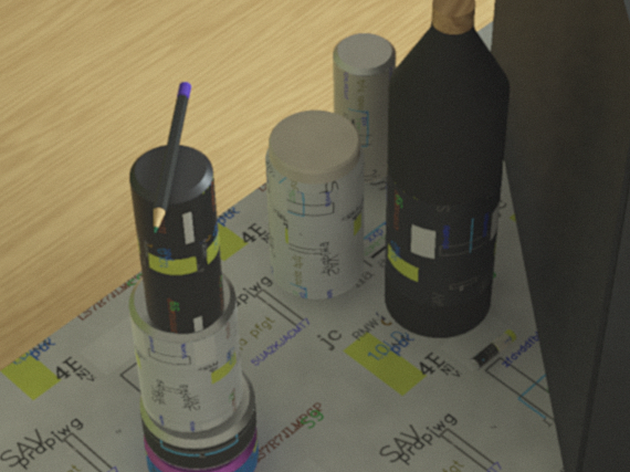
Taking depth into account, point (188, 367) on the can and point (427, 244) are 9.1 inches apart.
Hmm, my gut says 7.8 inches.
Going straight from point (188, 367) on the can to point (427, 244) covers 9.1 inches.
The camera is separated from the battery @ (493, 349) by 53.6 inches.
